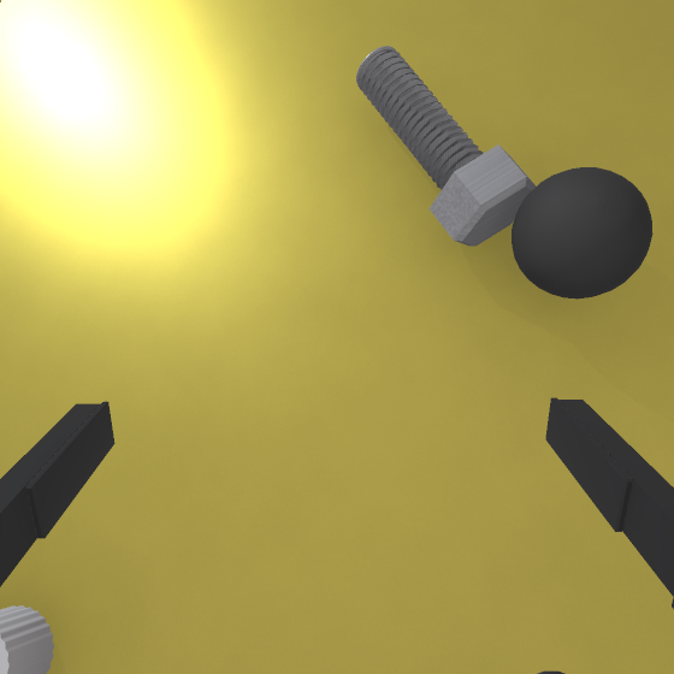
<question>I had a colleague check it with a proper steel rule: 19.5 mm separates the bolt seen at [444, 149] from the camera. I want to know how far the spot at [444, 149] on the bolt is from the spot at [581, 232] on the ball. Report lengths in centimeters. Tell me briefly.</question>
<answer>Close to 5.9 centimetres.</answer>
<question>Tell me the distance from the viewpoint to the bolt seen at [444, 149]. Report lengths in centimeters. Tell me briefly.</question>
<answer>Roughly 19.5 centimetres. The 19.5 mm figure must have the wrong number or unit.</answer>
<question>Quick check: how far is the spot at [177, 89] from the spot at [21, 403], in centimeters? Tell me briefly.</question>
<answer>Looks like 15 centimetres.</answer>
